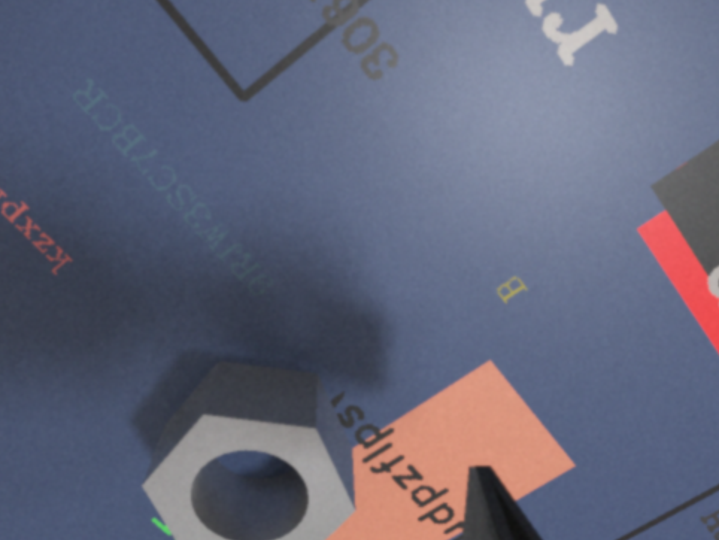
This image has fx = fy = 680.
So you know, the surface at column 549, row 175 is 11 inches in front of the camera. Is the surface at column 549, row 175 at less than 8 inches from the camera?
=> No.
